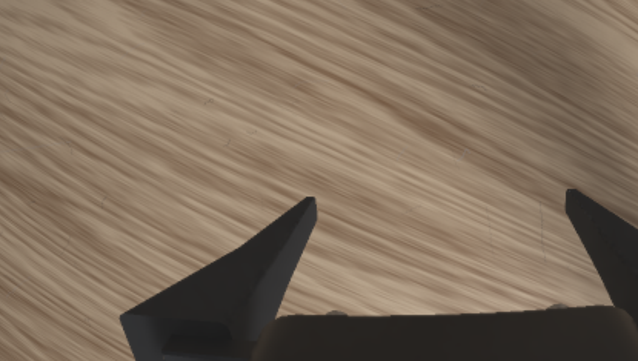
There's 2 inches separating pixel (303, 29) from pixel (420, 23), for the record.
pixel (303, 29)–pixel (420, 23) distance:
2 inches
